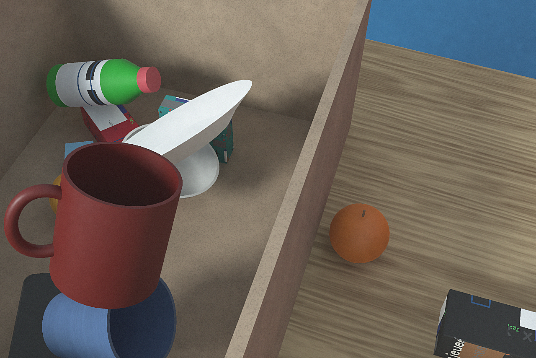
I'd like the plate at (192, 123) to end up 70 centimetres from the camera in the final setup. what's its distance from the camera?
72.2 centimetres
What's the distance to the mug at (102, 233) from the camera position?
46.1 centimetres
